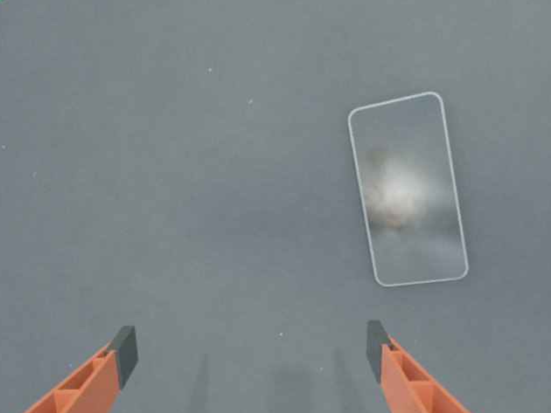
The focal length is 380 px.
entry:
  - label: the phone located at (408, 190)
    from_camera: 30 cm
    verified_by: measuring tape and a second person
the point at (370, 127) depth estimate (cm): 30.1
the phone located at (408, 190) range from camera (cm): 30
